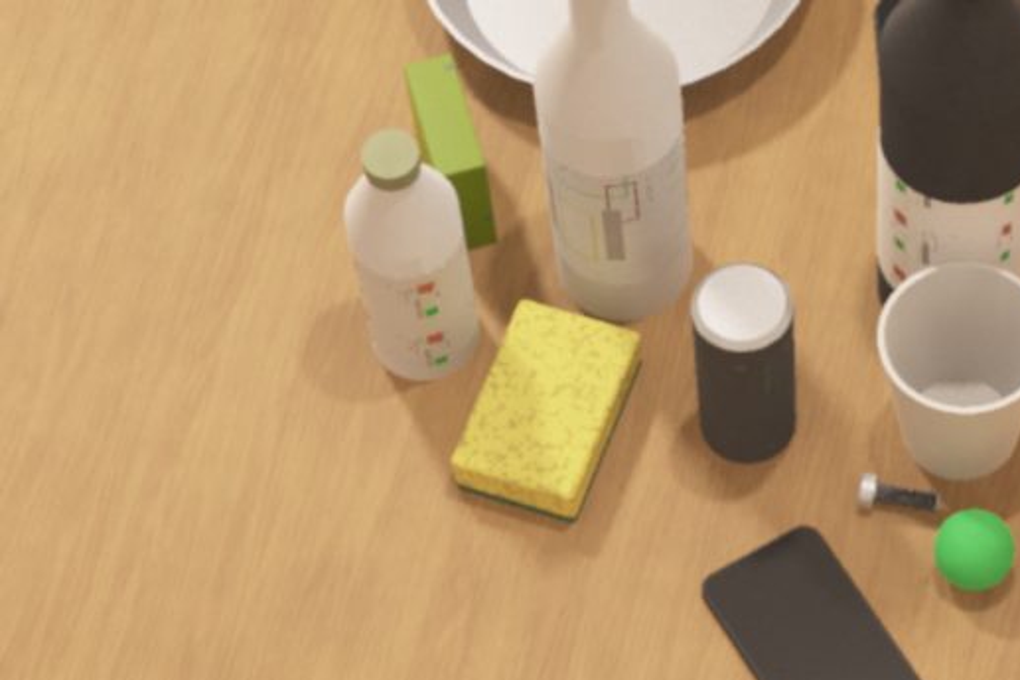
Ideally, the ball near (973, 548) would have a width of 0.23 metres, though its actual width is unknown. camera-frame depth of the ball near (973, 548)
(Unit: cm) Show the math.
Real span ≈ 4.1 cm
Edges: (934, 549), (1013, 549)
Span in pixels = 1013 − 934 = 79 px
Focal length ≈ 3840 px
Distance = focal length × real span / span in pixels = 3840 × 4.1 / 79 = 199.3 cm
